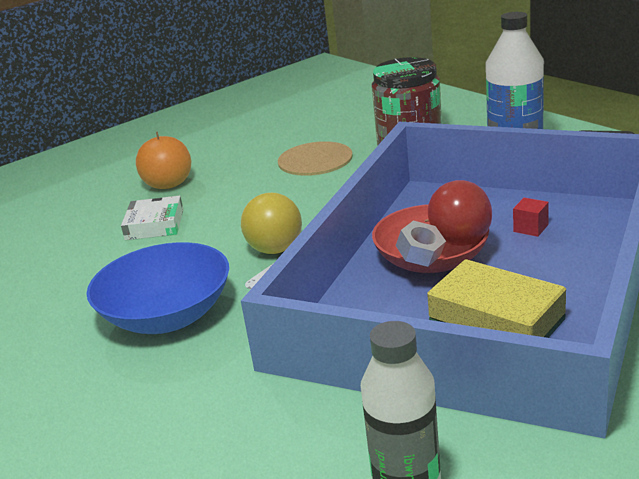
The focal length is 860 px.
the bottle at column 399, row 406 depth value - 0.562 metres.
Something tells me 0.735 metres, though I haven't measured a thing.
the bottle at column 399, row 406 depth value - 0.562 metres.
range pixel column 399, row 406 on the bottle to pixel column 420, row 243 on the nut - 0.272 metres.
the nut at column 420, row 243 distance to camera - 0.809 metres.
